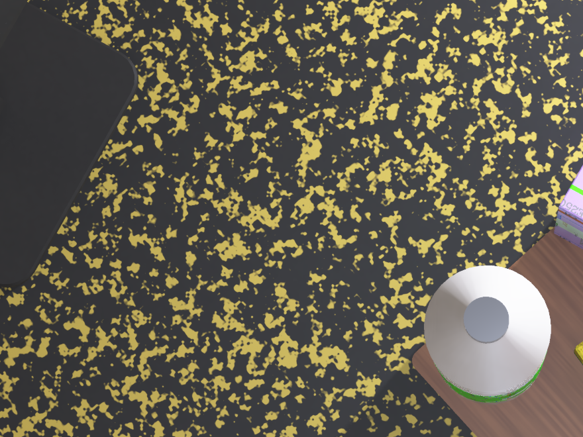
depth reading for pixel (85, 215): 1.73 metres
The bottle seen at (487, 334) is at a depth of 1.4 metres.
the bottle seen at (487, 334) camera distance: 1.4 metres
